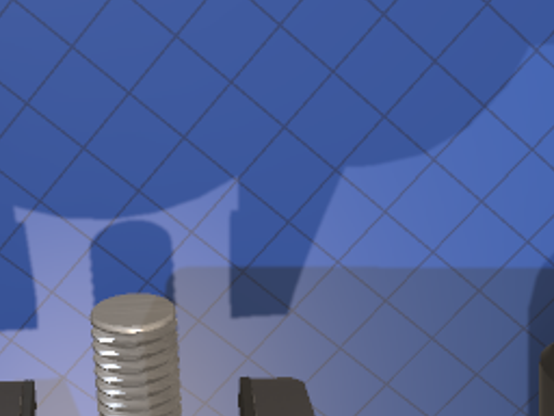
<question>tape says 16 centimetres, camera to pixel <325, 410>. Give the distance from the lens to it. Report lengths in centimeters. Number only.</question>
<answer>16</answer>
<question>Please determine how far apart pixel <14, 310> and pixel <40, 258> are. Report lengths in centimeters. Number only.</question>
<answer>0.9</answer>
